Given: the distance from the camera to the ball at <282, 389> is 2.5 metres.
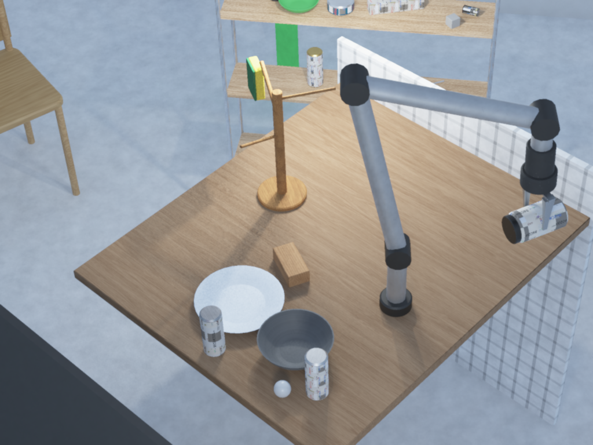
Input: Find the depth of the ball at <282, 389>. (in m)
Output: It's 2.5 metres away.
